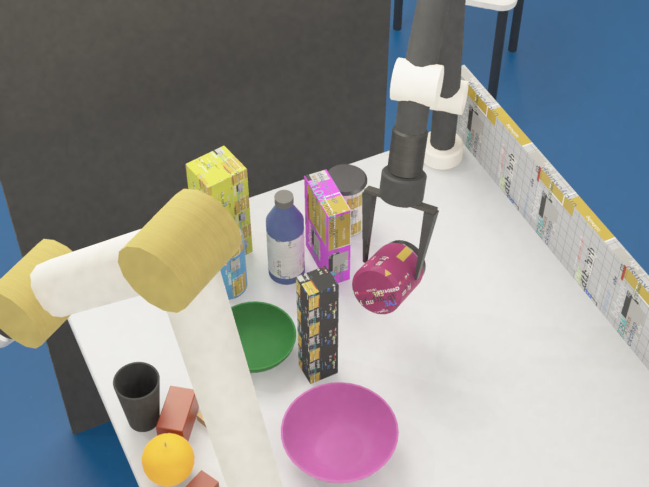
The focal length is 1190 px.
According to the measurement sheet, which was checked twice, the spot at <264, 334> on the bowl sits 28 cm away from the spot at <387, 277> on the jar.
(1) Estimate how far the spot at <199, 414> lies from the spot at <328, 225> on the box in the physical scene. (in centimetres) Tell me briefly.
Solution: 38.6 cm
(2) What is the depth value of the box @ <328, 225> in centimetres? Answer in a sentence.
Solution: That's 204.3 cm.
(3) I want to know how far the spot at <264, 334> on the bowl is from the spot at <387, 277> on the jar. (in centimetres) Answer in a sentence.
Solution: You said it's 28 cm.
